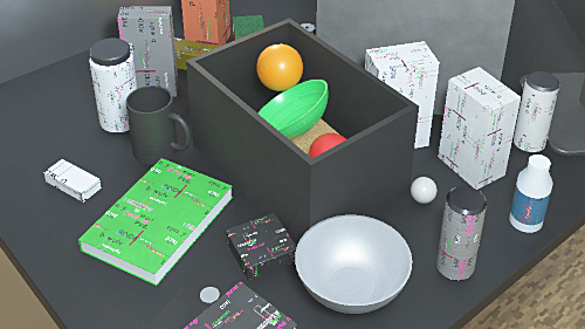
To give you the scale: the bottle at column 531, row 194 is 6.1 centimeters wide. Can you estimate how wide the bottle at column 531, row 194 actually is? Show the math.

True span = 6.1 cm (given)
So the width is 6.1 cm.
